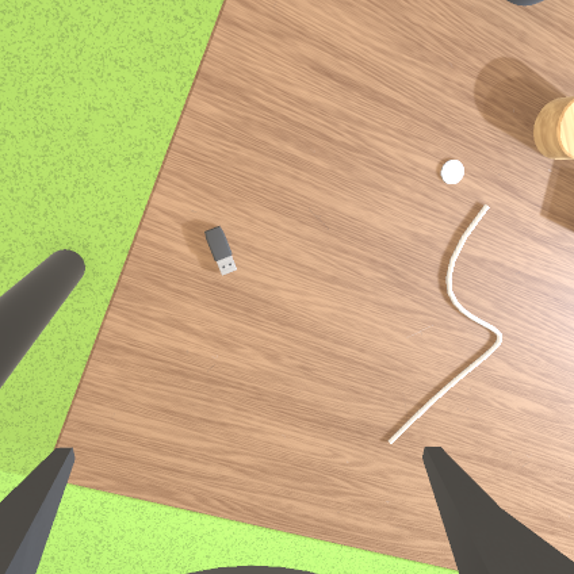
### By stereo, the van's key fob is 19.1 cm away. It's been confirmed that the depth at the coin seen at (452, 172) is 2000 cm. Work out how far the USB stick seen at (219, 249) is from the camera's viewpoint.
~35.1 cm

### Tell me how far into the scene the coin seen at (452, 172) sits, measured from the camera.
I think there's been a mix-up: it looks like 38.2 cm, not 2000 cm.

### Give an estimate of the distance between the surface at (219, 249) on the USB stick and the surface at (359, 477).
~24.5 cm

